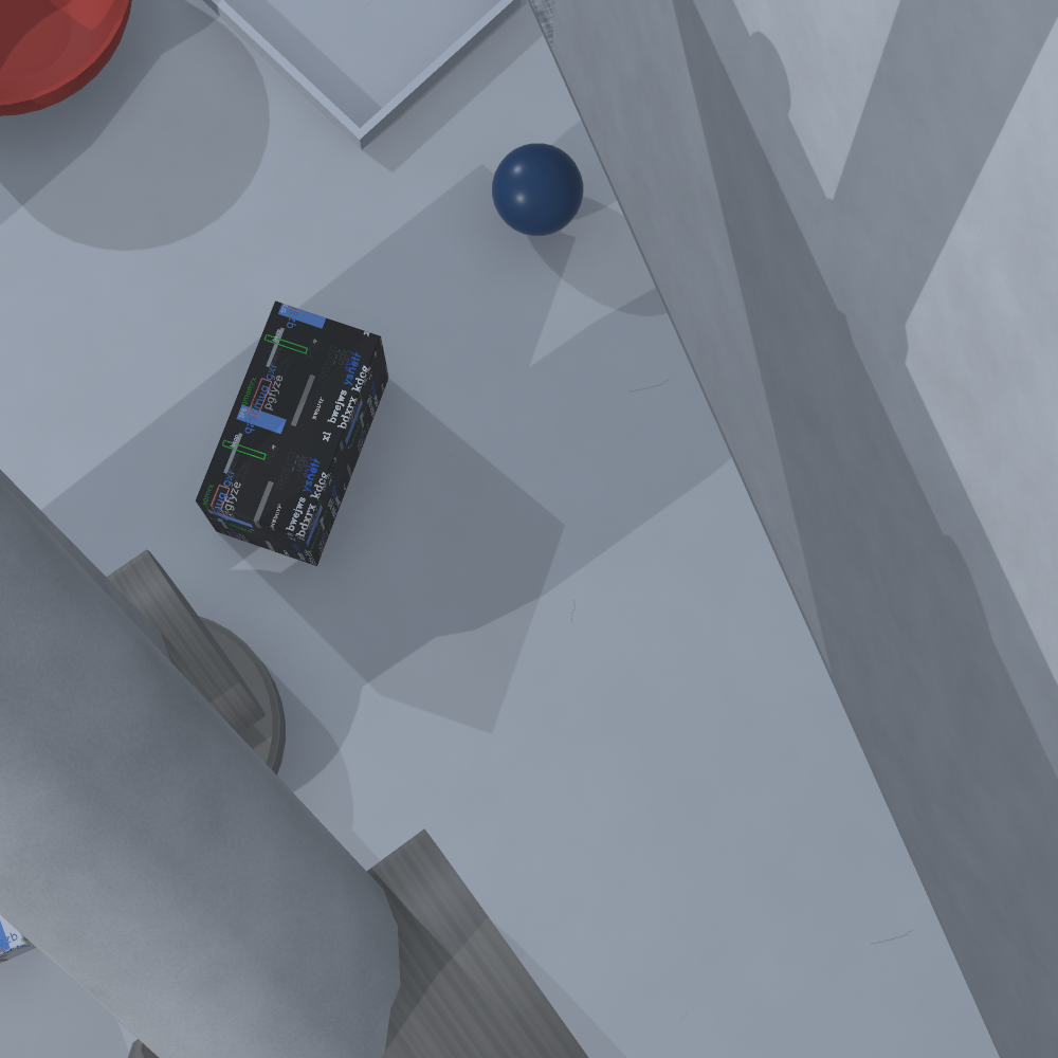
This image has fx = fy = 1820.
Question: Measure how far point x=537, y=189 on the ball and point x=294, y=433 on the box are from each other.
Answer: 21.4 cm.

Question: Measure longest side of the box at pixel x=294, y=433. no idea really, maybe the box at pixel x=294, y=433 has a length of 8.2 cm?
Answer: 14 cm.

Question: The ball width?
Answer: 5.5 cm.

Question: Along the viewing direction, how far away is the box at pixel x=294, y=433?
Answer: 103.9 cm.

